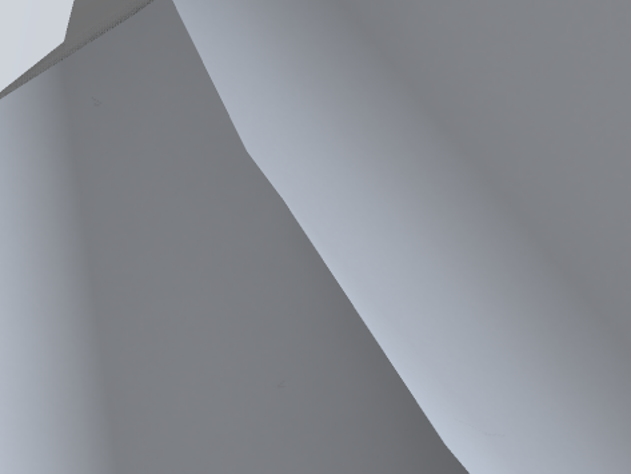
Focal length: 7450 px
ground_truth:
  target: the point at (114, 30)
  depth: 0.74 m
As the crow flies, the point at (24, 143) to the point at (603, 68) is 0.06 m.
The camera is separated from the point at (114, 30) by 0.74 m.
